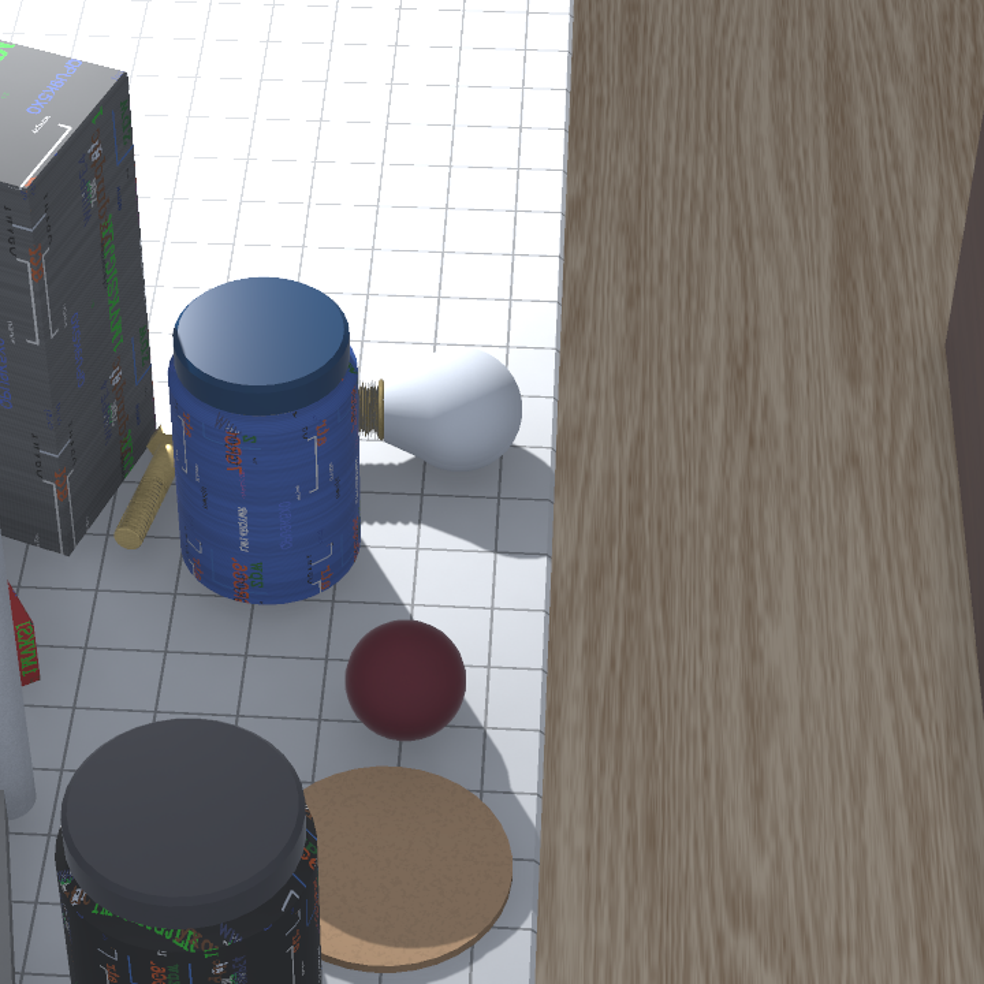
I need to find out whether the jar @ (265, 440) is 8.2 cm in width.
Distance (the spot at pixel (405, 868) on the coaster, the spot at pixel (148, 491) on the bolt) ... 21 cm
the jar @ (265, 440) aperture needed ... 7 cm
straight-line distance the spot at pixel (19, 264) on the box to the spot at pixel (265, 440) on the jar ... 11 cm
